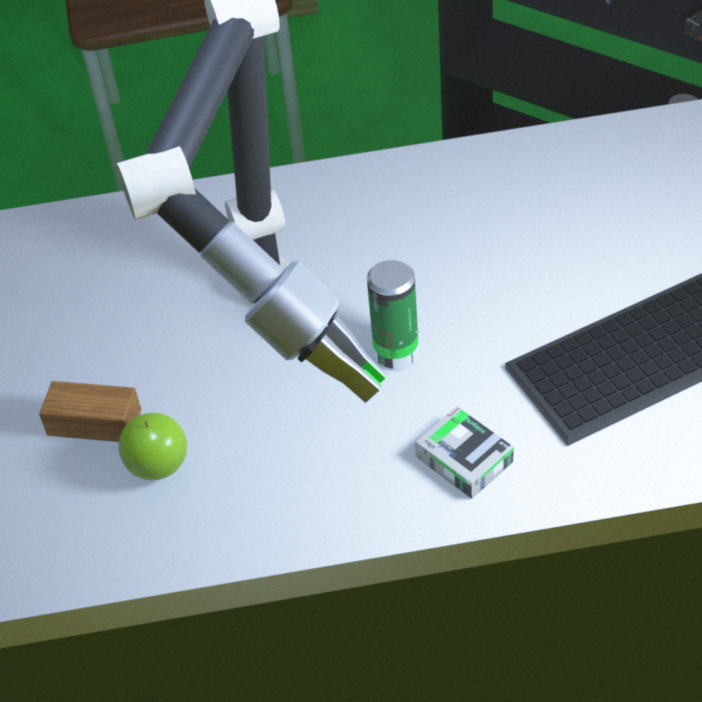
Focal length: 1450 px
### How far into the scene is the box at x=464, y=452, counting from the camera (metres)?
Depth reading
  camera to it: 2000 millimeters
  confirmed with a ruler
2

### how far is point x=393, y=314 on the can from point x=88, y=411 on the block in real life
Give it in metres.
0.46

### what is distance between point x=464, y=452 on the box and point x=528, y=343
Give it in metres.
0.25

